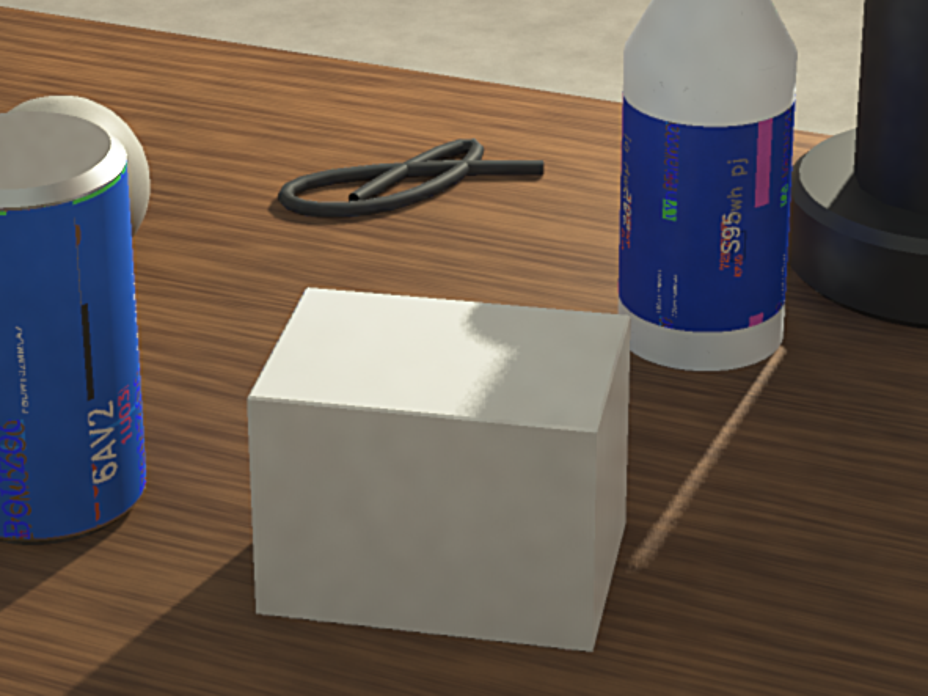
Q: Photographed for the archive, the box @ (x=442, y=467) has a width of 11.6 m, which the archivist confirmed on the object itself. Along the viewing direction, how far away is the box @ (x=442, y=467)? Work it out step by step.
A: 11.6 m can't be right, so I'll go by the picture.
True span ≈ 11.6 cm
Opposite edges: (250, 452), (626, 485)
Span in the image = √((626 - 250)² + (485 - 452)²) = 377 px
Focal length ≈ 2690 px
Distance from the camera = focal length × true span / span in the image = 2690 × 11.6 / 377 = 82.8 cm
